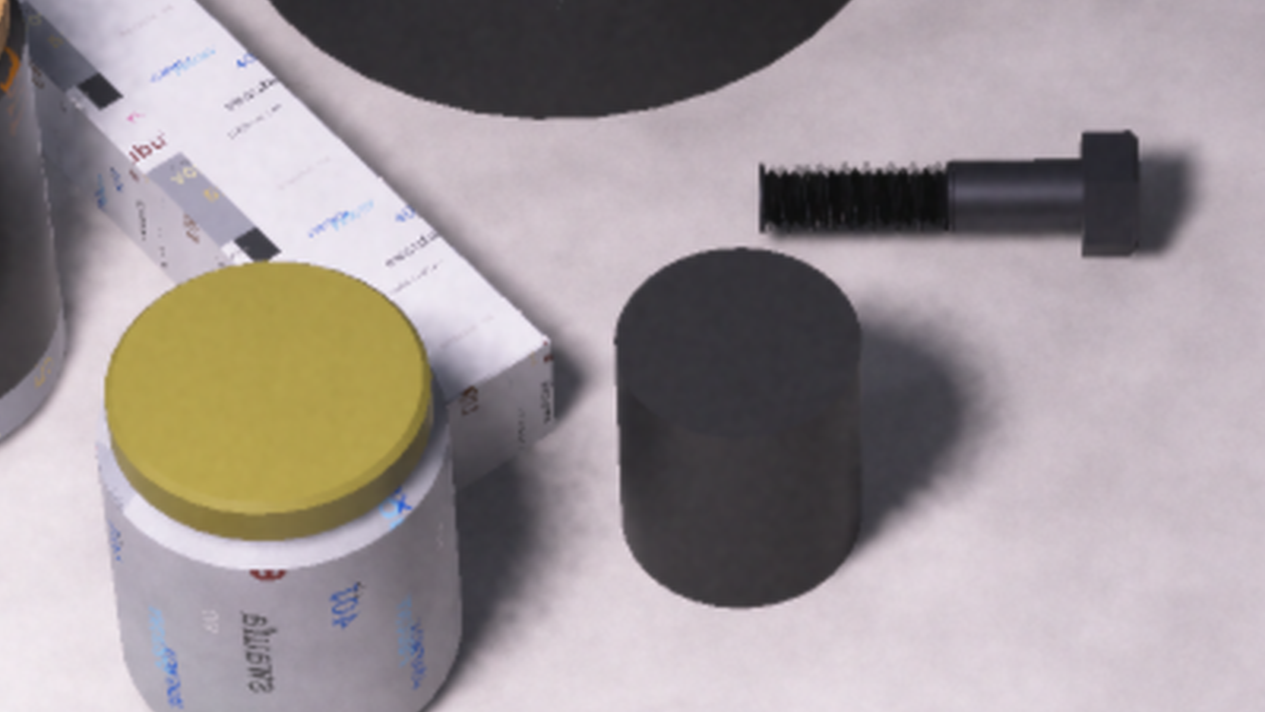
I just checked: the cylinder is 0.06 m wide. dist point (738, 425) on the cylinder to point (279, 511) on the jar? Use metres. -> It comes to 0.12 m.
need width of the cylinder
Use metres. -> You said it's 0.06 m.
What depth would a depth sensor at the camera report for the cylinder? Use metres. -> That's 1.75 m.
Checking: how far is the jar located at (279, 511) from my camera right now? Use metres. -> The camera is 1.7 m from the jar located at (279, 511).
